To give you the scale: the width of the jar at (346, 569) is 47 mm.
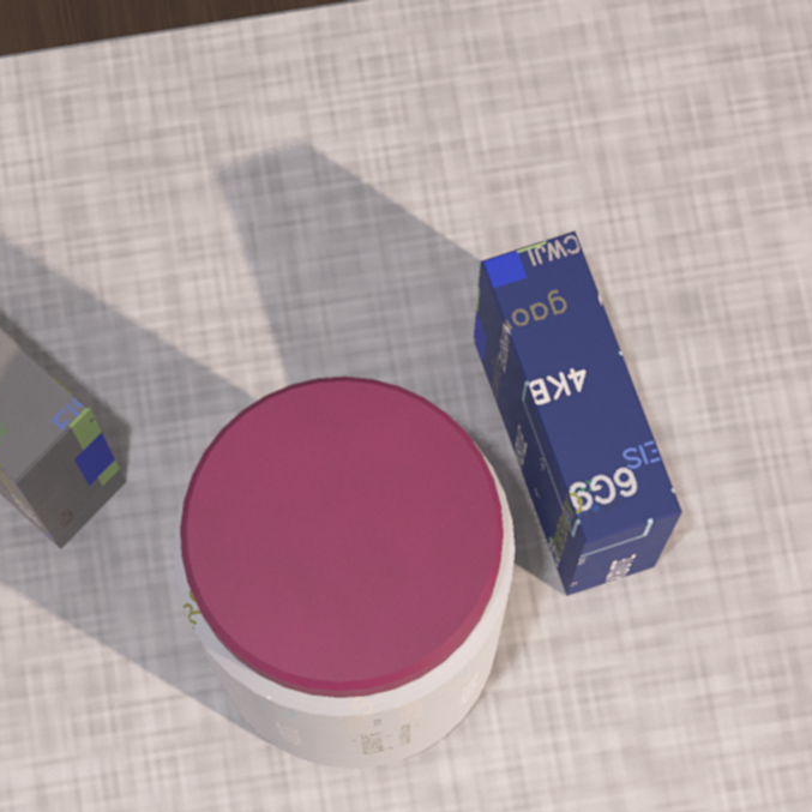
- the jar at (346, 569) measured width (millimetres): 47
